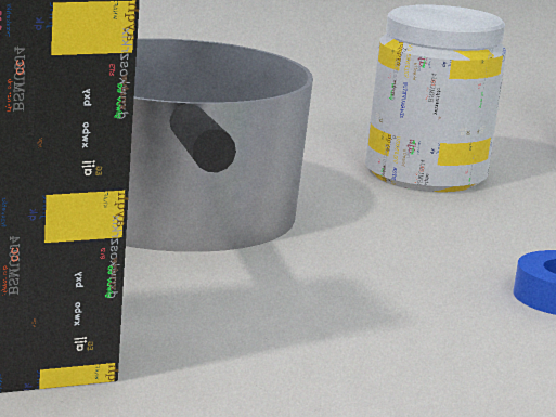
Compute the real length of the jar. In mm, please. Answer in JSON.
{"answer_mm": 130}

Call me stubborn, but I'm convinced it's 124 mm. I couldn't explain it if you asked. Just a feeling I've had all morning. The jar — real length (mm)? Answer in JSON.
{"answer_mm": 130}

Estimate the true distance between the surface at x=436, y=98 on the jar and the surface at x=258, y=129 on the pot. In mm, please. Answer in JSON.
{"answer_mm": 186}

